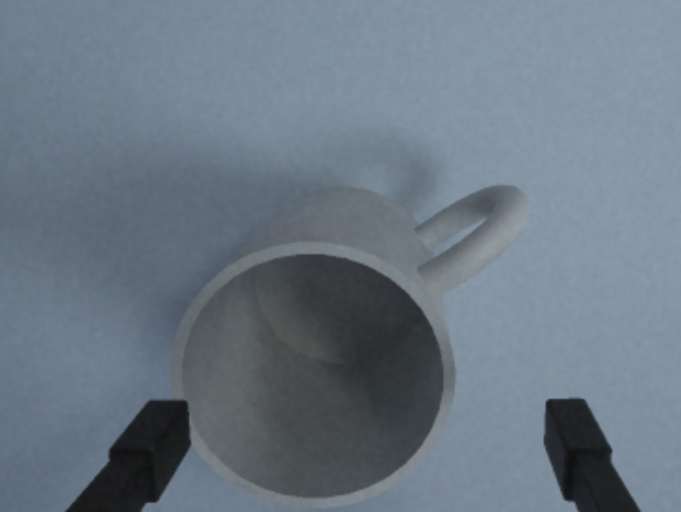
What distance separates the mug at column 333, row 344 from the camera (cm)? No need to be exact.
24 cm

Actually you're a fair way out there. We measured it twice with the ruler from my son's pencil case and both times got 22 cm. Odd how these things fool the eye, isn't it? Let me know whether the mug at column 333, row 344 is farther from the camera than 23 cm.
No

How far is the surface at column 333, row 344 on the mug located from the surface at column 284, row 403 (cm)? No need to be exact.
4 cm

